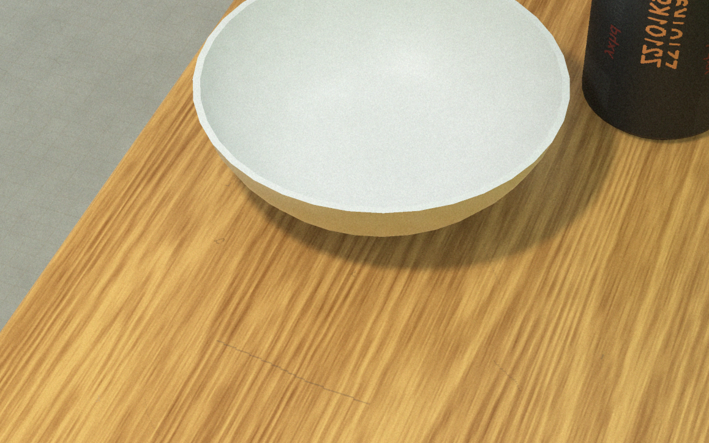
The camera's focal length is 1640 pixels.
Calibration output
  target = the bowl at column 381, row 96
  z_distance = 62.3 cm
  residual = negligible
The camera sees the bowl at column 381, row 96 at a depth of 62.3 cm.
